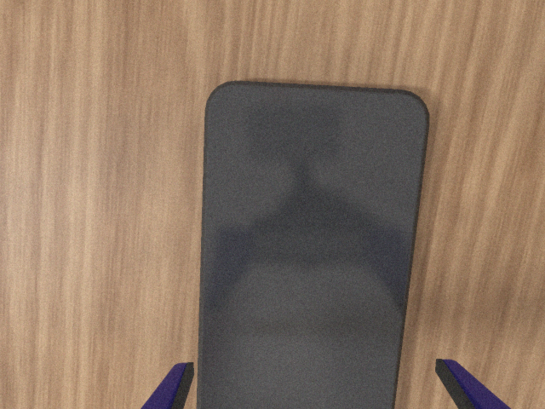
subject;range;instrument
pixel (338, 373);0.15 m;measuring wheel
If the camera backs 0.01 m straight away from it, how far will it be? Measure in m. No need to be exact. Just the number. 0.16
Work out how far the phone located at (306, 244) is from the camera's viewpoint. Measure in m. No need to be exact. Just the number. 0.14
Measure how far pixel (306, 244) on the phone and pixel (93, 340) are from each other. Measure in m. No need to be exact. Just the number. 0.1
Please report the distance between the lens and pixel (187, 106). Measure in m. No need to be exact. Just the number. 0.14
